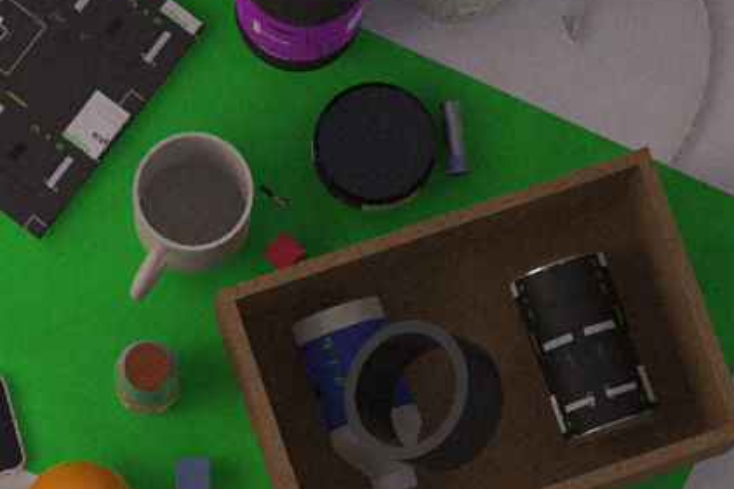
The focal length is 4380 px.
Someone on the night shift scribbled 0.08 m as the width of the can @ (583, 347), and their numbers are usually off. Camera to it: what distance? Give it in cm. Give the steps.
Actual size ≈ 6.5 cm
Endpoints: (537, 363), (629, 331)
Apparent size = √((629 - 537)² + (363 - 331)²) = 97 px
Distance = focal length · actual size / apparent size = 4380 · 6.5 / 97 = 293.5 cm
